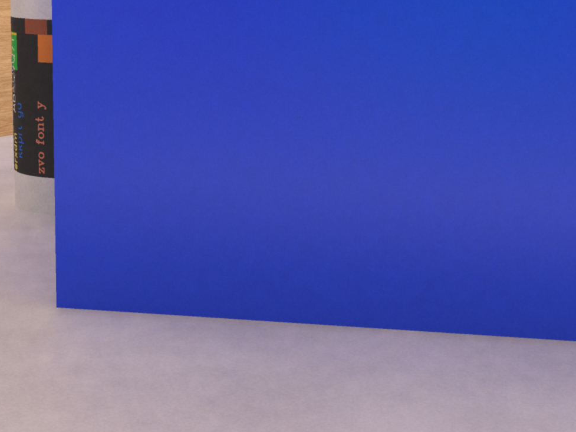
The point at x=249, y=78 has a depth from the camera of 32 cm.
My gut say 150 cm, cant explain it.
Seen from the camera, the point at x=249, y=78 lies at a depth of 32 cm.
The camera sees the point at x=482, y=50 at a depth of 31 cm.
